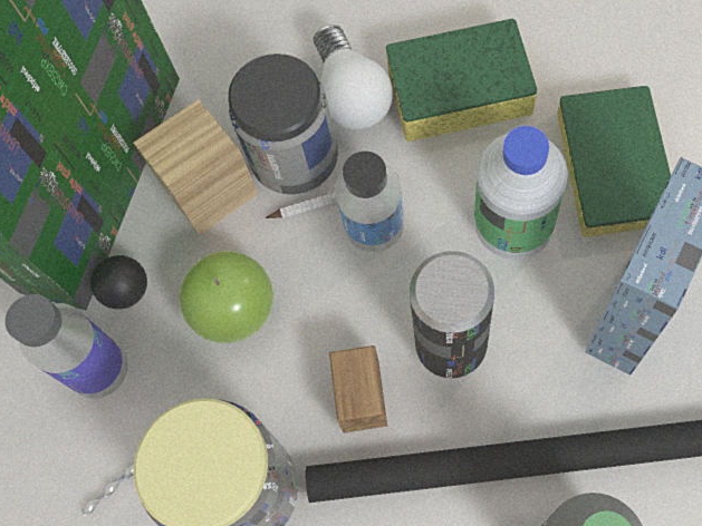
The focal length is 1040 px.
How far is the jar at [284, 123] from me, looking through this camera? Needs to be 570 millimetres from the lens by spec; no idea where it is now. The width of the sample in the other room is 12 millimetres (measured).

It's 719 millimetres away.

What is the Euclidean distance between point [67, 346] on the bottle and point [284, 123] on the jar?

They're about 202 millimetres apart.

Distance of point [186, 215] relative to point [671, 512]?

Looks like 404 millimetres.

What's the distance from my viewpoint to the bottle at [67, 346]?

The depth is 682 millimetres.

